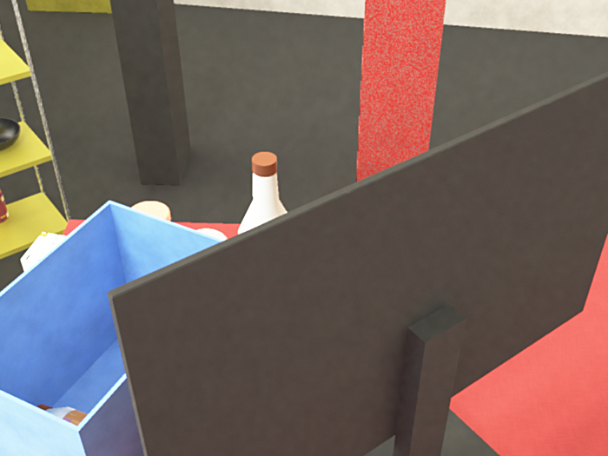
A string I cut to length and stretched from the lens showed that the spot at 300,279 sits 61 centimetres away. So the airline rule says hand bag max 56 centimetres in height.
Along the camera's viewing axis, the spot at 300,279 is 61 centimetres out.
